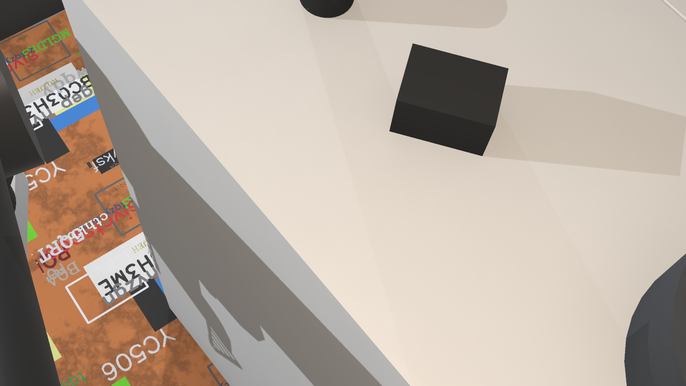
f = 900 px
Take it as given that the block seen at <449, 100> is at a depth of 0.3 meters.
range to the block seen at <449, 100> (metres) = 0.3
